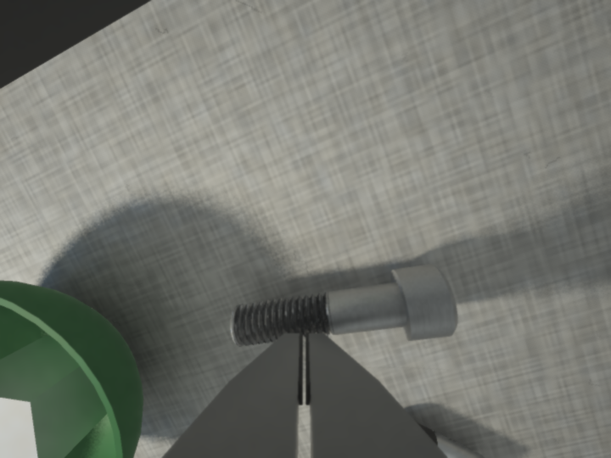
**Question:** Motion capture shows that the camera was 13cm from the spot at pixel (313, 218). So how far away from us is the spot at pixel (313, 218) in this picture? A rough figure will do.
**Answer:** It's 13cm.

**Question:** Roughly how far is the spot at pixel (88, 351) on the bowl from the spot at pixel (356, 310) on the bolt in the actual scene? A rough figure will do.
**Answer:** 11cm

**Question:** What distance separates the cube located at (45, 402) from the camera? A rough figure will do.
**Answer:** It's 11cm away.

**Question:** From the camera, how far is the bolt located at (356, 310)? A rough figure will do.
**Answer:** The depth is 11cm.

